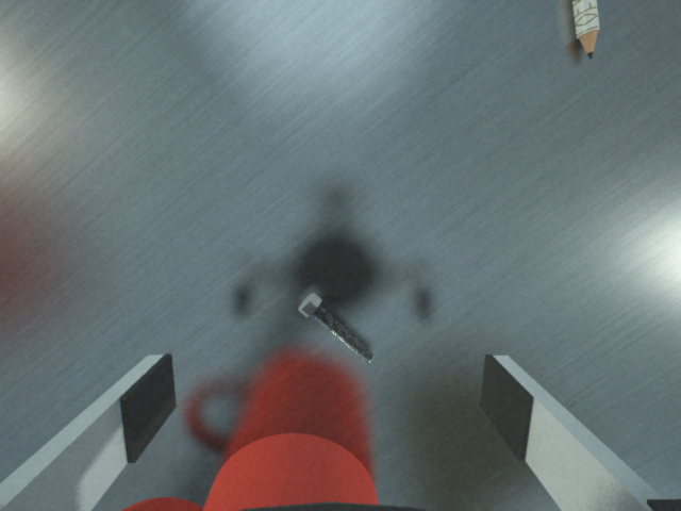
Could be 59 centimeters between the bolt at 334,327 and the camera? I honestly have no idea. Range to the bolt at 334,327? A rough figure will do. Approximately 15 centimeters
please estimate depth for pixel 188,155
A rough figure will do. Approximately 14 centimeters
